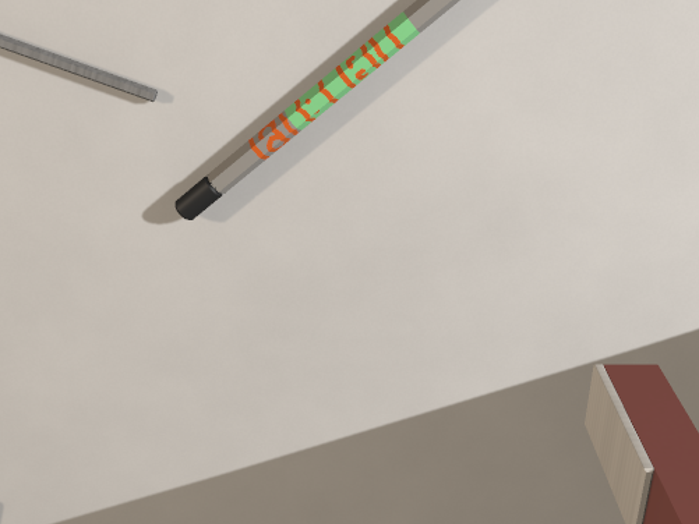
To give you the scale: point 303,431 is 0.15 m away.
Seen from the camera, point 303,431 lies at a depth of 0.15 m.
